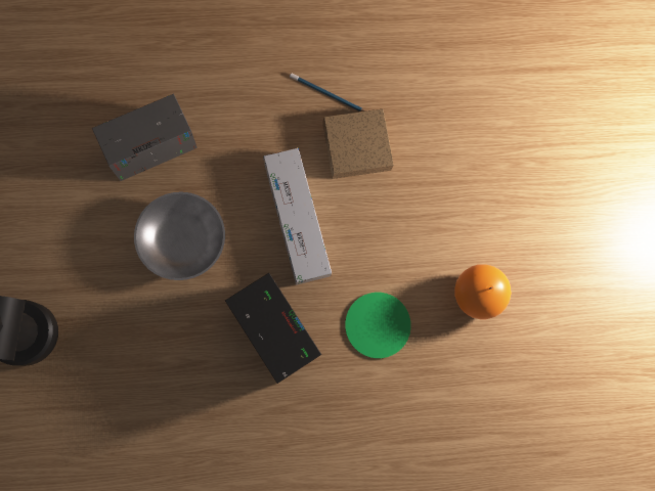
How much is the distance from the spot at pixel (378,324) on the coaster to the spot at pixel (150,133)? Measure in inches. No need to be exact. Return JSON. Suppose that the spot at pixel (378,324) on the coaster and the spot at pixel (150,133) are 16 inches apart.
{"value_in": 16}

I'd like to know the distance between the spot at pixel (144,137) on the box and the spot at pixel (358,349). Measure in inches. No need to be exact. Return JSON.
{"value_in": 16}

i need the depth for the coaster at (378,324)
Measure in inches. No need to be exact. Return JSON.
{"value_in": 41}

